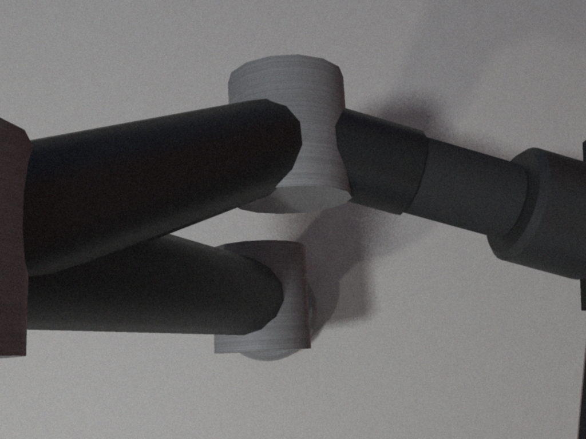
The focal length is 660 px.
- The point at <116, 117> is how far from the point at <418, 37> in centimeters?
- 29.9 cm
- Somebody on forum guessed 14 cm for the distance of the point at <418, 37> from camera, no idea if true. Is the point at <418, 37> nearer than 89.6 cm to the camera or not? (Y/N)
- Y
